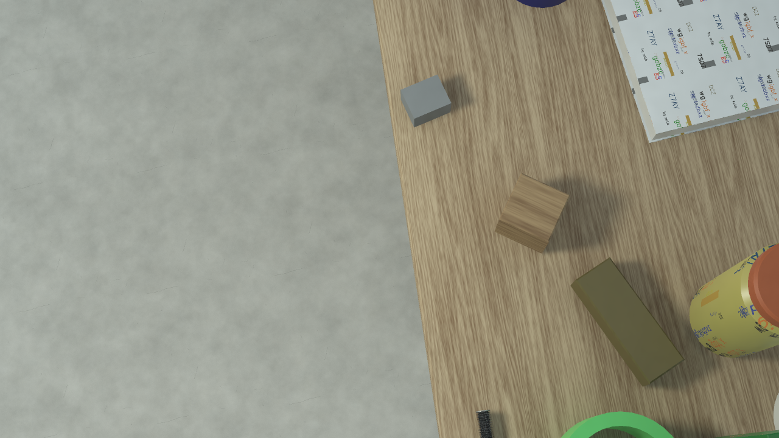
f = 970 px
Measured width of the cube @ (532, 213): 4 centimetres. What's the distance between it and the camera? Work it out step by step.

Physical size = 4.0 cm (your figure)
Endpoints: (507, 202), (556, 224)
Apparent size = sqrt((556 - 507)^2 + (224 - 202)^2) = 54 px
Distance = focal length * physical size / apparent size = 970 * 4.0 / 54 = 71.9 cm
